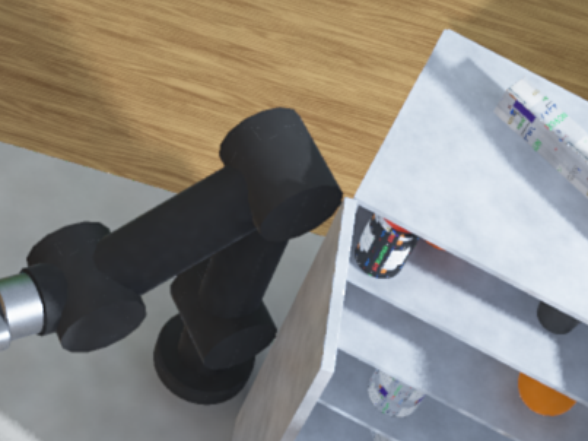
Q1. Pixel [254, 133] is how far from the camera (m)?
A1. 1.64

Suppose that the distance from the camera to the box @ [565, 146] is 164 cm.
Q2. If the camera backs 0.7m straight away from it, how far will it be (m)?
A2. 2.34

